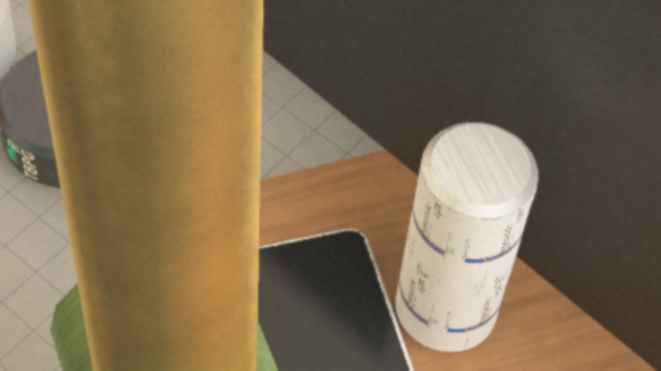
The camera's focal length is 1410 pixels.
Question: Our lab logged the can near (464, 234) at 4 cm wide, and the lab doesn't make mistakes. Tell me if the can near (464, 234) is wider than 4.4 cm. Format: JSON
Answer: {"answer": false}

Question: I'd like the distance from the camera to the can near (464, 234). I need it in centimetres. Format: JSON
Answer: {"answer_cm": 50.1}

